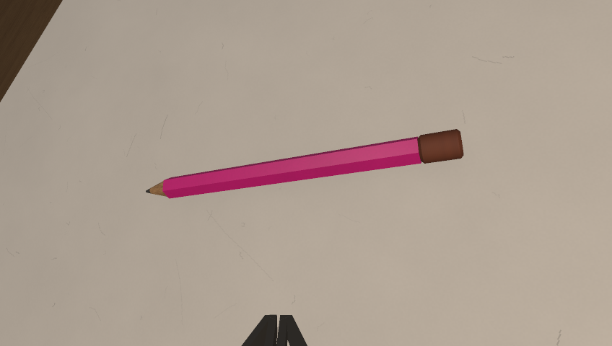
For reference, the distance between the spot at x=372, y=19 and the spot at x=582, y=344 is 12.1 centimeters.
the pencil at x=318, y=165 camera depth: 12.8 centimeters
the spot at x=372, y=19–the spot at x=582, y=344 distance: 12.1 centimeters
